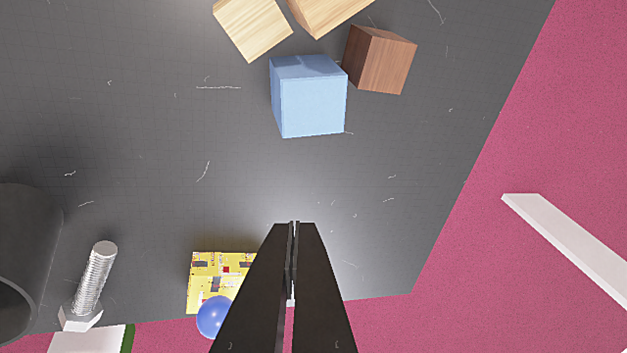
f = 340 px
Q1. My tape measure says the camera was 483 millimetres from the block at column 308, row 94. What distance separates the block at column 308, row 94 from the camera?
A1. 483 millimetres

